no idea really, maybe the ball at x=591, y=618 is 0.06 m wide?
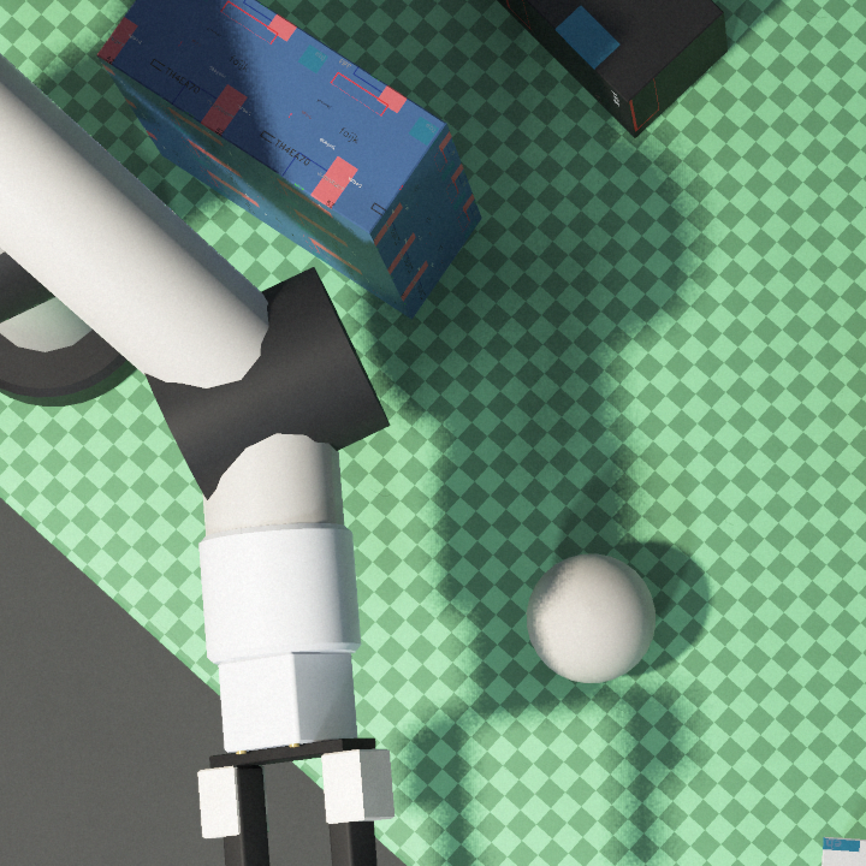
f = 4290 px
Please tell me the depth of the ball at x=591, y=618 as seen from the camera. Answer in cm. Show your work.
Real size ≈ 6.5 cm
Endpoints: (527, 618), (654, 618)
Size in pixels = 654 − 527 = 127 px
Depth = focal length × real size ÷ size in pixels = 4290 × 6.5 ÷ 127 = 219.6 cm
